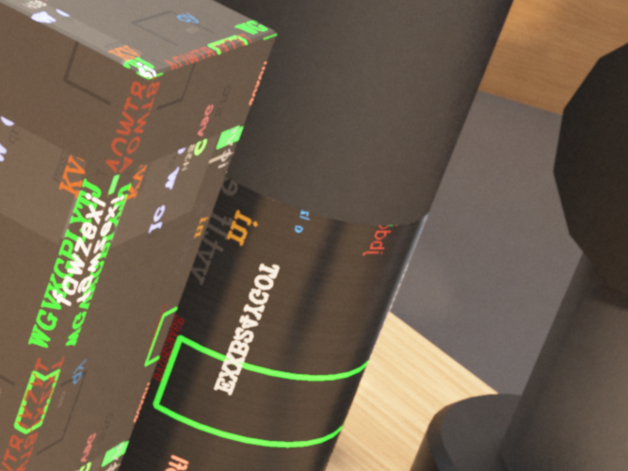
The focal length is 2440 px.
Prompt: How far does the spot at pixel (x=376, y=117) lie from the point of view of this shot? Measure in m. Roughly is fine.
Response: around 0.73 m

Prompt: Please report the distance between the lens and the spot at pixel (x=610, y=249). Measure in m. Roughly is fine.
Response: around 0.84 m

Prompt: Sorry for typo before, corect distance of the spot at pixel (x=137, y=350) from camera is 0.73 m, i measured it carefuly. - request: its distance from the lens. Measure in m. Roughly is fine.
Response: 0.73 m

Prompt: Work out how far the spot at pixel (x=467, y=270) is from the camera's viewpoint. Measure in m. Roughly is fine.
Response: around 3.9 m

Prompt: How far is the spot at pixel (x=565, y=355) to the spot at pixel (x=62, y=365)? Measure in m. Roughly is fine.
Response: around 0.29 m

